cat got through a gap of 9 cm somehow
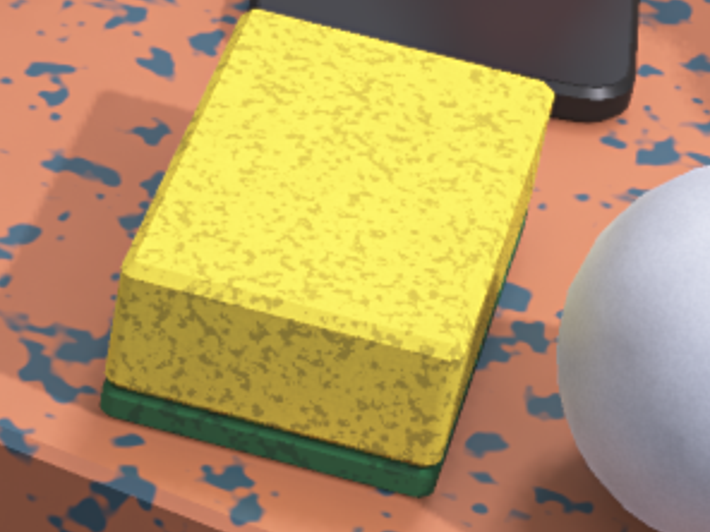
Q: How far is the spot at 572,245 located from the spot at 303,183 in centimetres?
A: 7.5 cm
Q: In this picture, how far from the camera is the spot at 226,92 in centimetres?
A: 76.9 cm
